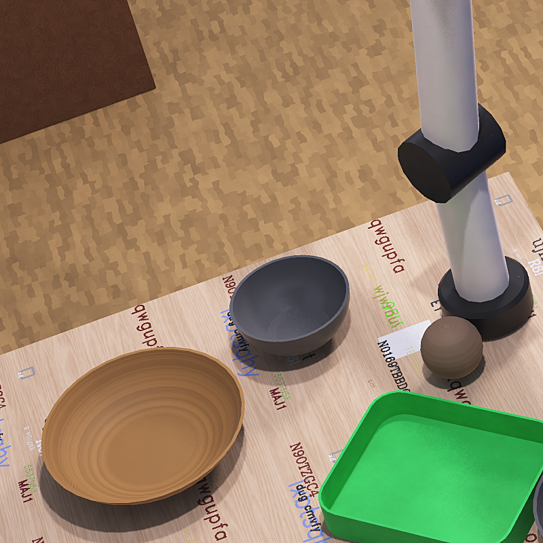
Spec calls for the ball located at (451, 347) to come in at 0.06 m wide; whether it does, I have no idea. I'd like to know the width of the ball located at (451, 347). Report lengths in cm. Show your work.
Distance ≈ 217.5 cm
Edges: (429, 325), (473, 369)
Size in pixels = √((473 - 429)² + (369 - 325)²) = 62 px
Focal length ≈ 2420 px
True size = distance × size in pixels / focal length = 217.5 × 62 / 2420 = 5.6 cm
